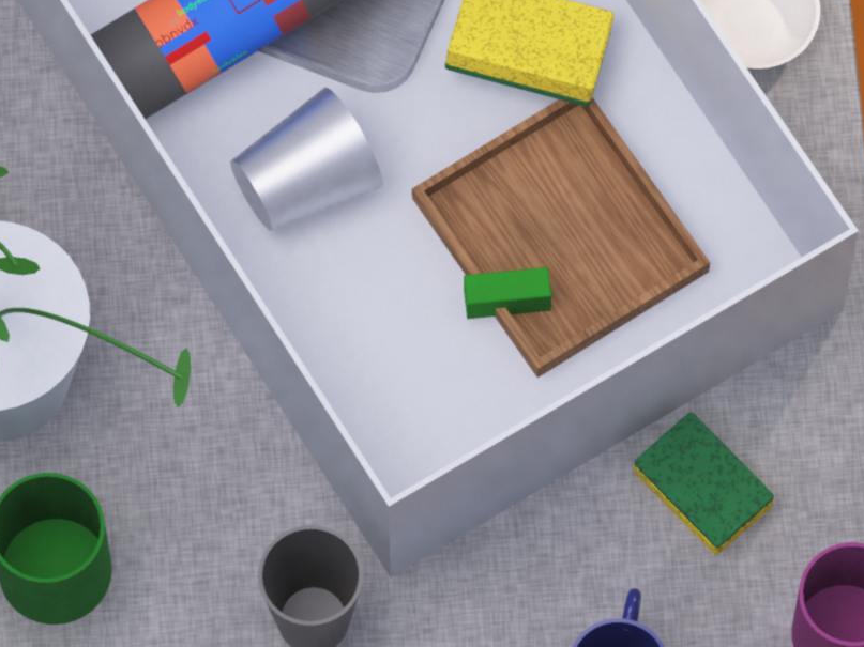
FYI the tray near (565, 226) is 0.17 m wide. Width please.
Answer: It's 0.17 m.
